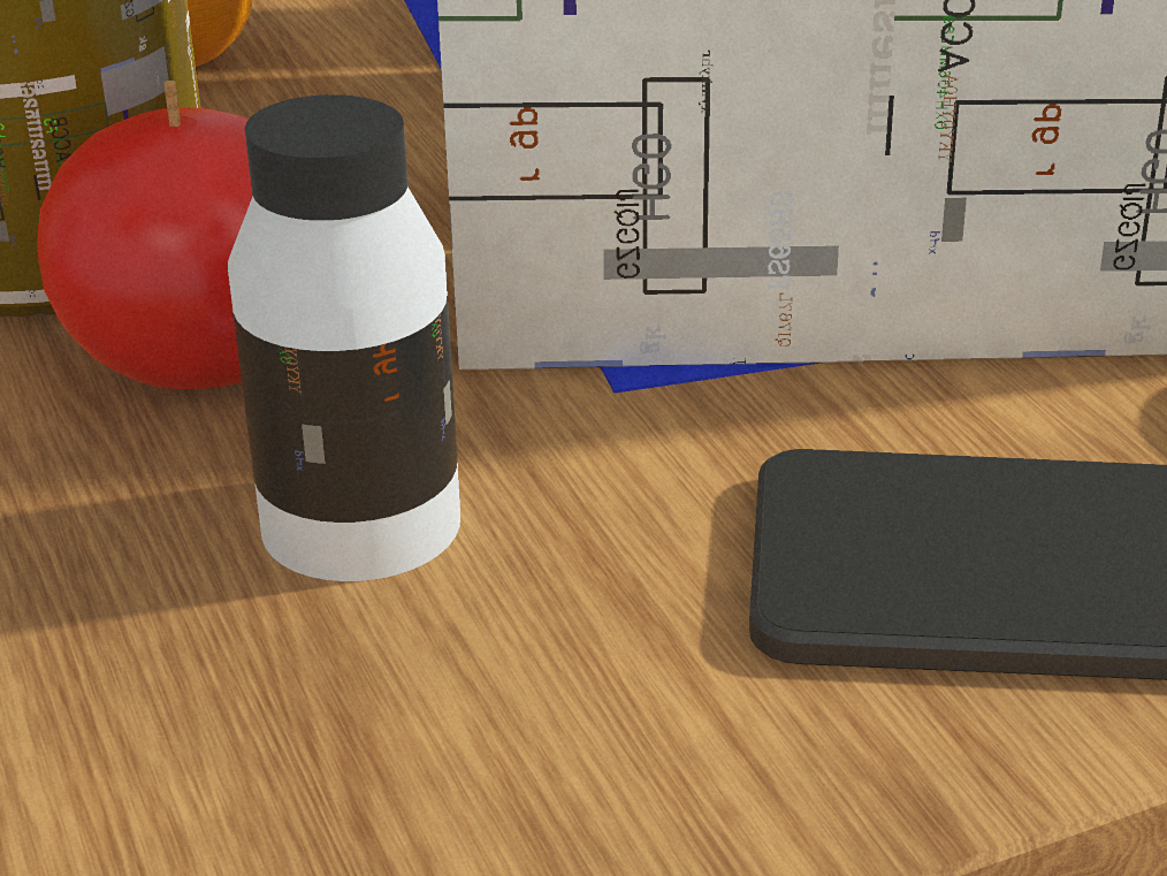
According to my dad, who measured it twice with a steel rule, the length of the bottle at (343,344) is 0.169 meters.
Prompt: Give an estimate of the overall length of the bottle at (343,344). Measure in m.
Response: 0.169 meters

